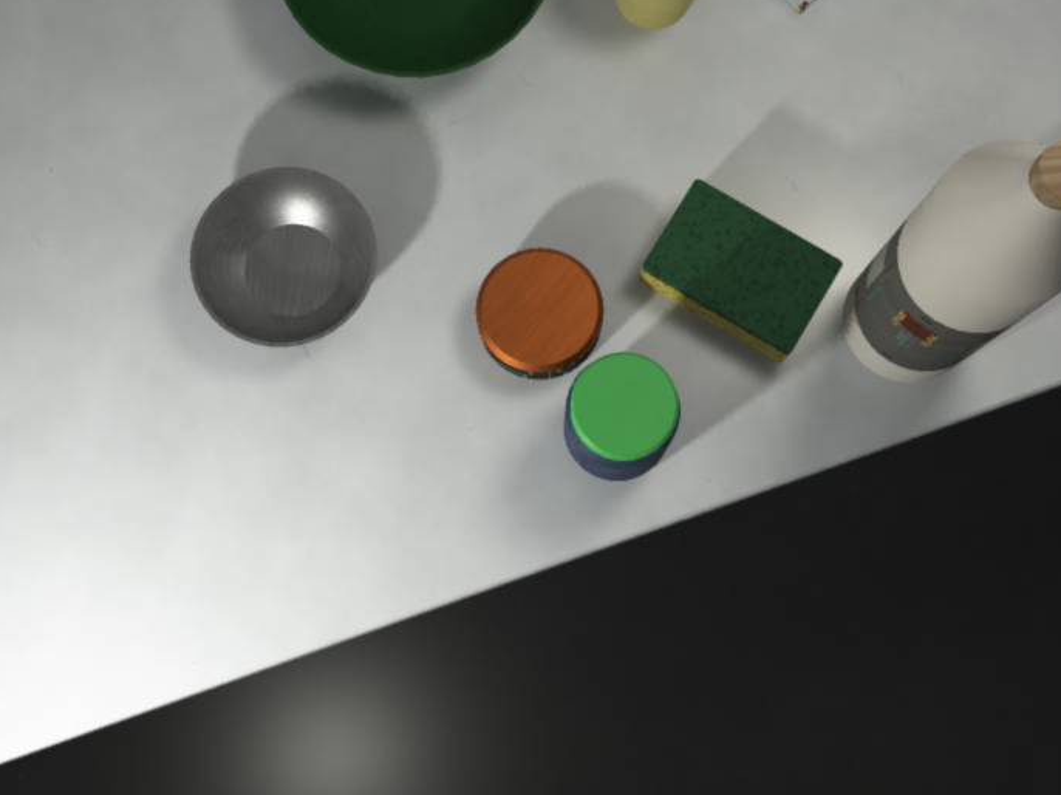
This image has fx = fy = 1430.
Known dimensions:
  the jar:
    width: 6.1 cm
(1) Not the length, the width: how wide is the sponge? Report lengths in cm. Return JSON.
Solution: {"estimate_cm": 6.9}
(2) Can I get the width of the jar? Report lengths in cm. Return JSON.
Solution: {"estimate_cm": 6.1}
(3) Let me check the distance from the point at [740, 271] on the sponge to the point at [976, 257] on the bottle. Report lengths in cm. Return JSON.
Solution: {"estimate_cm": 20.8}
